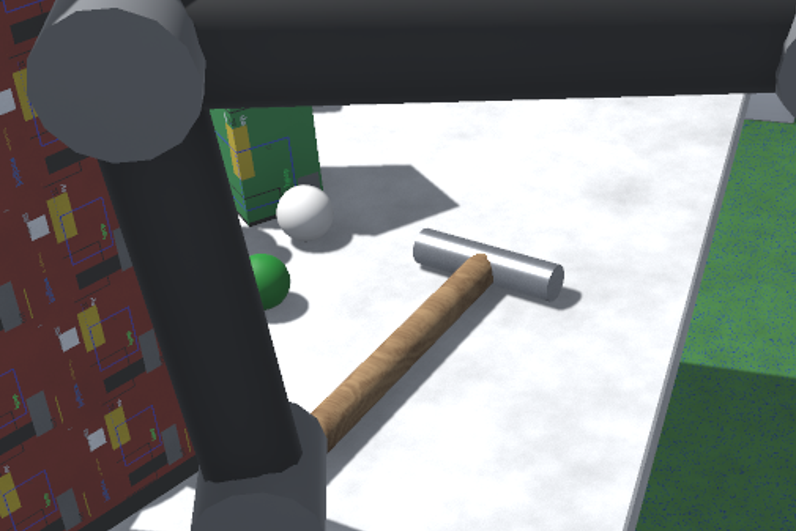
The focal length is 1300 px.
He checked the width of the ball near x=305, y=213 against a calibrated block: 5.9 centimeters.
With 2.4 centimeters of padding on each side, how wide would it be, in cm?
10.7 centimeters
